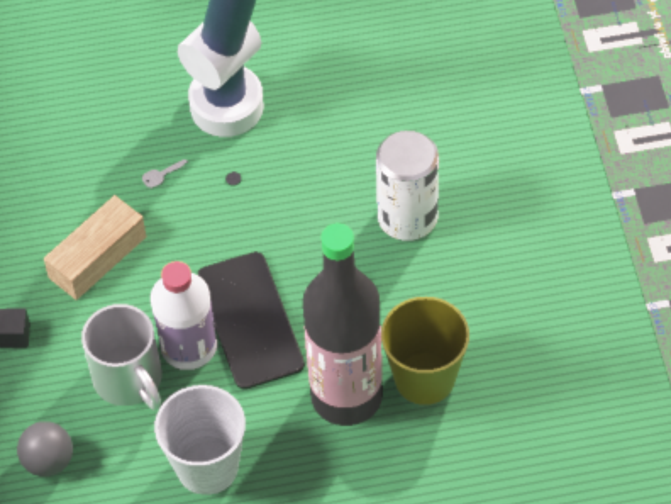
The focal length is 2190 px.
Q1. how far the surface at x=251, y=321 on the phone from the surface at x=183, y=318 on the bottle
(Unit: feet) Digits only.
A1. 0.4

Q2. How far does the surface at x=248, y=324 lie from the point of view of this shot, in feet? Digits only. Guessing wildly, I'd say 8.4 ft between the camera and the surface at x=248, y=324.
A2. 7.7

